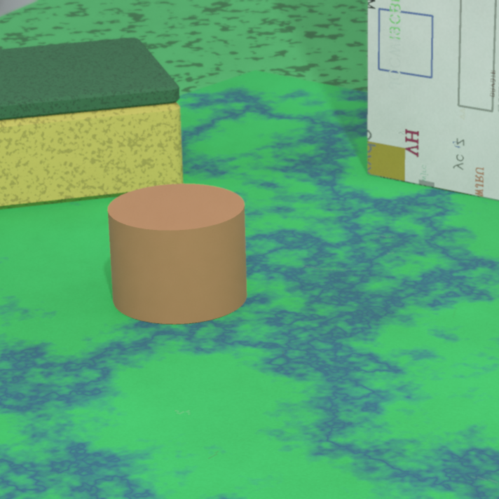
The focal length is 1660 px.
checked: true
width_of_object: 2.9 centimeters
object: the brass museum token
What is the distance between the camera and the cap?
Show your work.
Physical size ≈ 3.7 cm
Opposite edges: (111, 256), (245, 251)
Size in pixels = sqrt((245 - 111)^2 + (256 - 251)^2) = 134 px
Distance from the camera = focal length * physical size / size in pixels = 1660 * 3.7 / 134 = 45.8 cm
